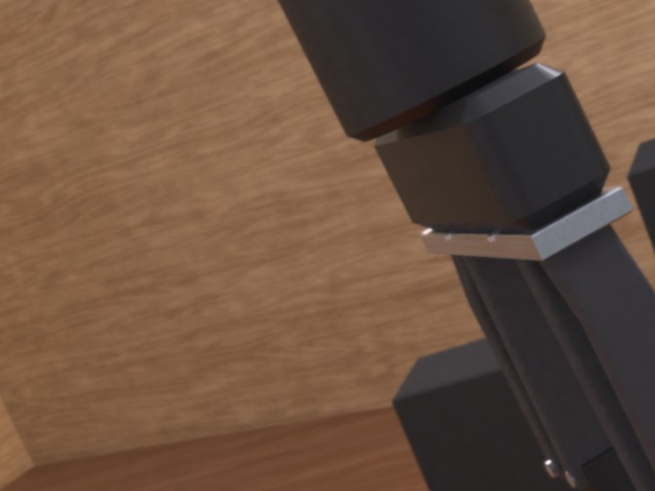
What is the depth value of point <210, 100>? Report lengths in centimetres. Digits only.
330.6
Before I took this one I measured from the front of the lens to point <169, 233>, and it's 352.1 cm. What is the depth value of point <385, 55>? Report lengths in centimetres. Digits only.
30.3
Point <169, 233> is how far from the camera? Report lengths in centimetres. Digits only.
352.1
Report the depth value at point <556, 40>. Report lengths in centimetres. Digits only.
275.5
